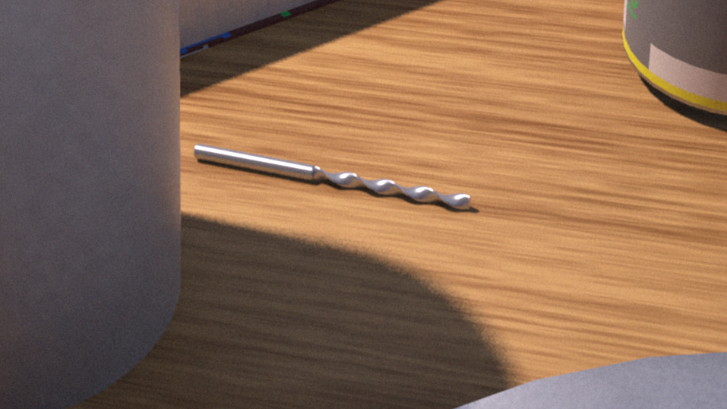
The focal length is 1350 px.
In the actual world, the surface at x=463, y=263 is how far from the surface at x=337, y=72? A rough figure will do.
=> About 7 cm.
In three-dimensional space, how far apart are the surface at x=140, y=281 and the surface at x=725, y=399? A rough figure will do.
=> About 9 cm.
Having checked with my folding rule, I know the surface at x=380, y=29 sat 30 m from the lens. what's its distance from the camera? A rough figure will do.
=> Roughly 30 cm. The 30 m figure must have the wrong number or unit.
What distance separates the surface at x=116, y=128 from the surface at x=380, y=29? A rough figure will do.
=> About 12 cm.
